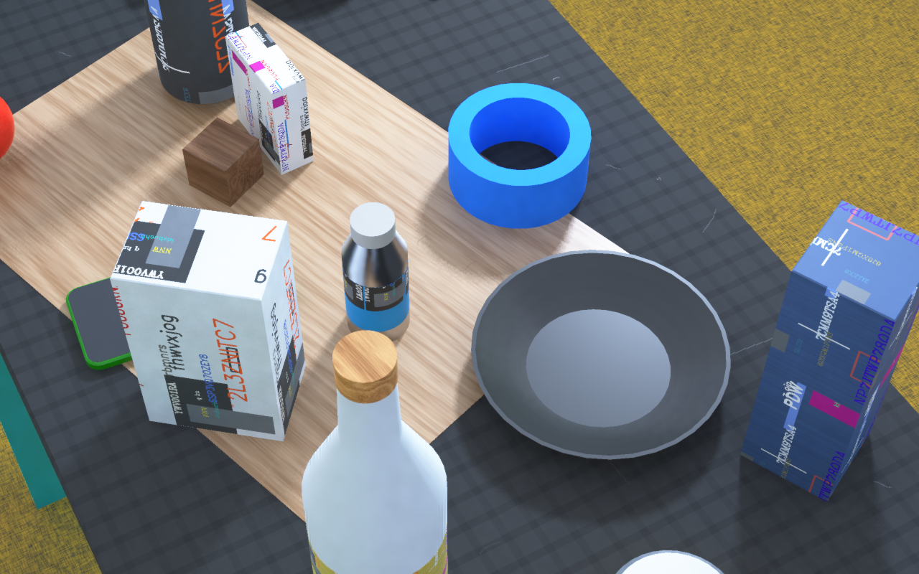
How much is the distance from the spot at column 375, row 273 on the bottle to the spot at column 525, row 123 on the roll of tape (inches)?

9.2 in

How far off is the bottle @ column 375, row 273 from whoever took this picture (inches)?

40.2 in

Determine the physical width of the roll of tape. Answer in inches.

4.1 in

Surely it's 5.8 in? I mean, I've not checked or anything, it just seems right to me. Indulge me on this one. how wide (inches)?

4.1 in

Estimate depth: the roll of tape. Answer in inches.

46.9 in

